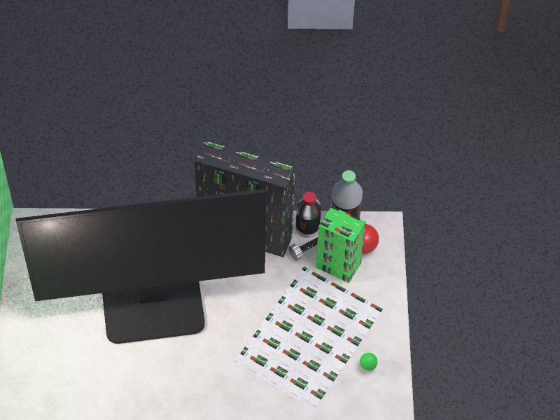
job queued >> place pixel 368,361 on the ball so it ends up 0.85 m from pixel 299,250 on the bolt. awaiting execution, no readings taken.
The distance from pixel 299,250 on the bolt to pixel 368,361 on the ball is 0.32 m.
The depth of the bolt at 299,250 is 3.31 m.
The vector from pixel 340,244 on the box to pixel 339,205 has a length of 0.11 m.
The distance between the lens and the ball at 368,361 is 3.15 m.
